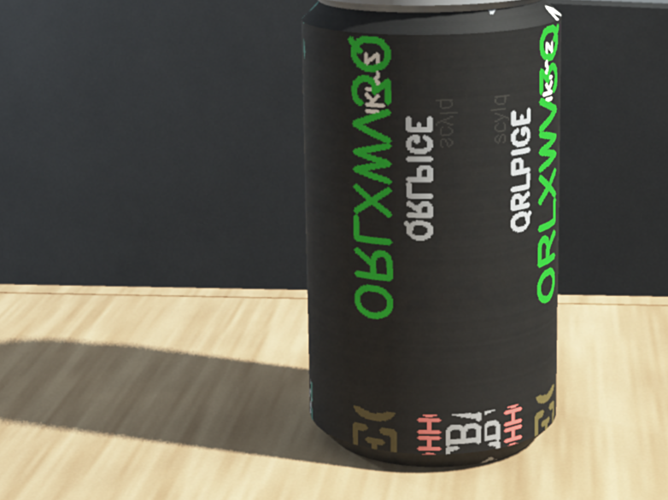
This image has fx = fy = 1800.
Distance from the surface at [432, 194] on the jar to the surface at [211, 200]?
About 63 cm.
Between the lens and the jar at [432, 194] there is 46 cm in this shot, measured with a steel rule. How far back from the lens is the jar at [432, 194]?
Based on your figure, 46 cm.
